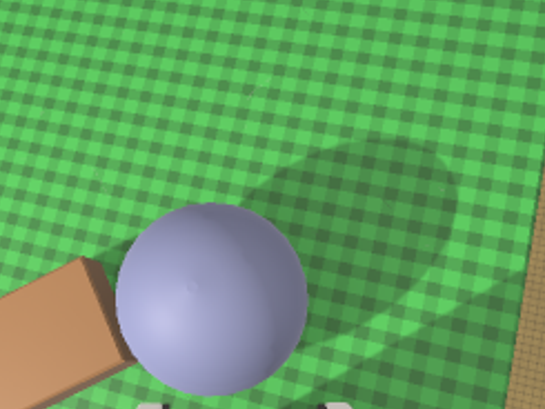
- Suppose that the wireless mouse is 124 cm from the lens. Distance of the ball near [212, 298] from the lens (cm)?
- roughly 19.1 cm
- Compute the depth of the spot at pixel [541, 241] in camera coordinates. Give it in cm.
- roughly 118.6 cm
